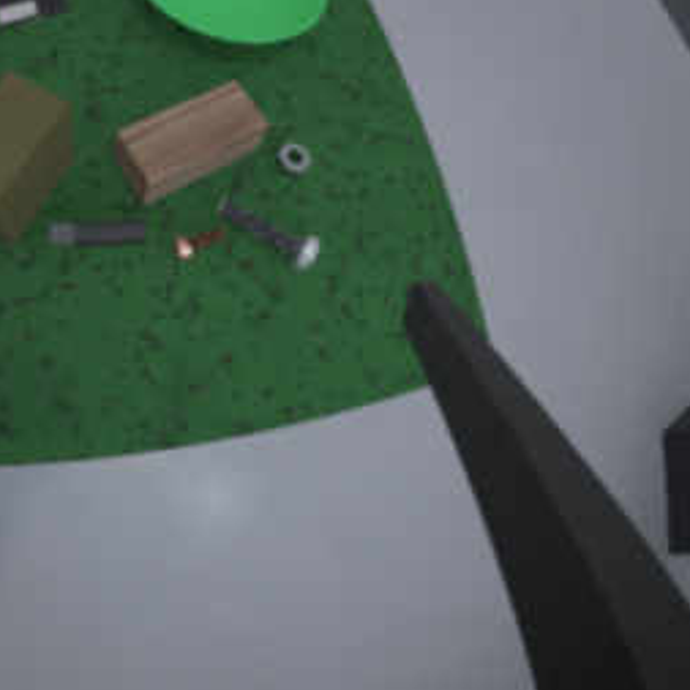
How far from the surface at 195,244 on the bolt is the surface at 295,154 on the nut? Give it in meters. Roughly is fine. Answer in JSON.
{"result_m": 0.1}
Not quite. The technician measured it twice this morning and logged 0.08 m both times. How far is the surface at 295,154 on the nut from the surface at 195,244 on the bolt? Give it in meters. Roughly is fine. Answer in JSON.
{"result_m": 0.08}
